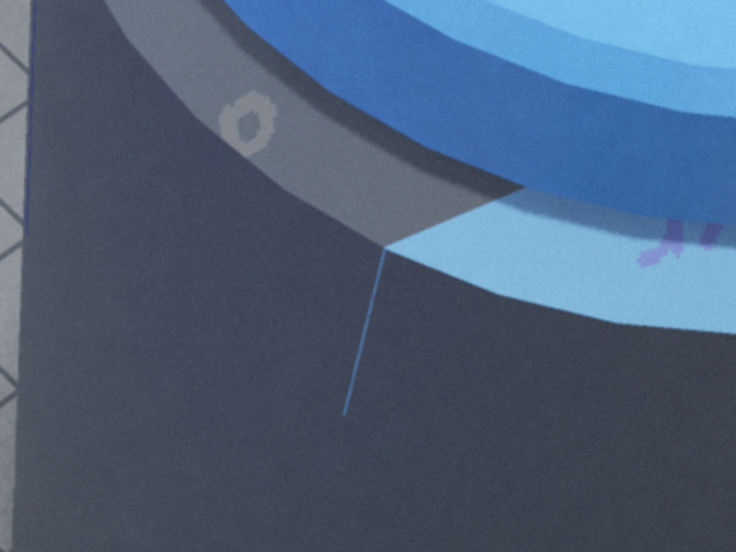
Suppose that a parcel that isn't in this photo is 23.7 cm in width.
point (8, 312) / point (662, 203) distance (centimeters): 16.6
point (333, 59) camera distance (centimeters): 16.3
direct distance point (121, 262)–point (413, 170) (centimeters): 3.6
